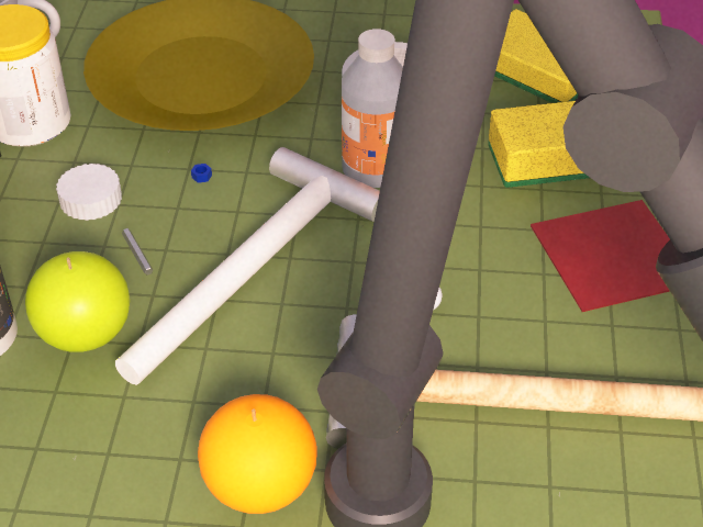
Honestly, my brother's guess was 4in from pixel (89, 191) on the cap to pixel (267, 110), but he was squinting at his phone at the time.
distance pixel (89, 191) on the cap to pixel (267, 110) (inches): 7
